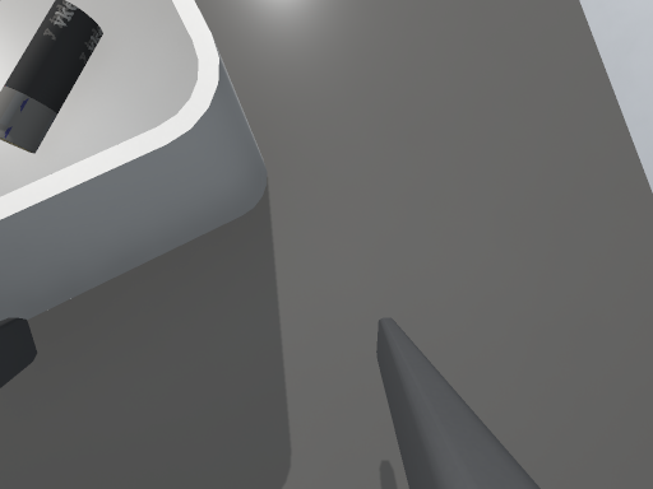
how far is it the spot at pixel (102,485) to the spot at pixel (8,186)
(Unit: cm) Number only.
10.5
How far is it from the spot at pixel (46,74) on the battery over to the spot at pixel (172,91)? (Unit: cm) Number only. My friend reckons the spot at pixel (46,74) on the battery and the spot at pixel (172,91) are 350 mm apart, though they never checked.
3.7
